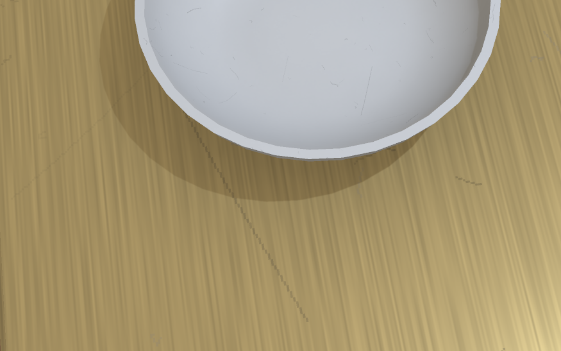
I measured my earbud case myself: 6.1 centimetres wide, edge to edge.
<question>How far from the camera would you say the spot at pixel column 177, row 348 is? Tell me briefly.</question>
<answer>37.3 centimetres.</answer>
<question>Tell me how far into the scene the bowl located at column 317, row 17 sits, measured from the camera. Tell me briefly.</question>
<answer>Approximately 41.7 centimetres.</answer>
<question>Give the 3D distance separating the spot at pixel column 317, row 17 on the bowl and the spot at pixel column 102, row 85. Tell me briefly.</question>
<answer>roughly 7.2 centimetres</answer>
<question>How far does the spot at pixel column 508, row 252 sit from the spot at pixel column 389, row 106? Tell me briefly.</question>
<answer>My estimate is 5.8 centimetres.</answer>
